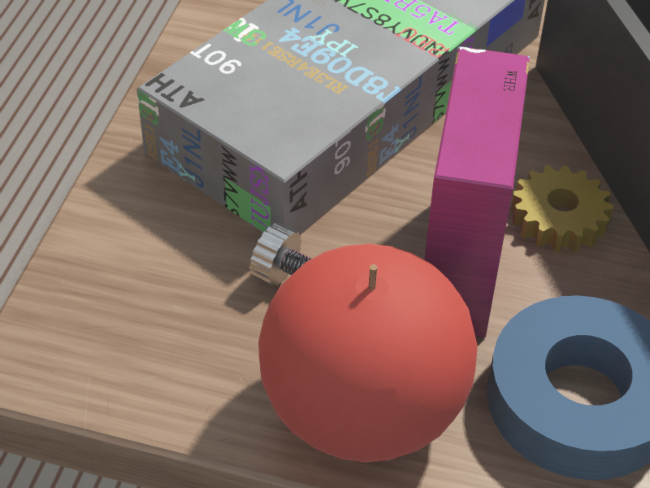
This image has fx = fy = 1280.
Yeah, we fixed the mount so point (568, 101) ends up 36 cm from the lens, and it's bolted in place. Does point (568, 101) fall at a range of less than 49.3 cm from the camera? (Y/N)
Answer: Y
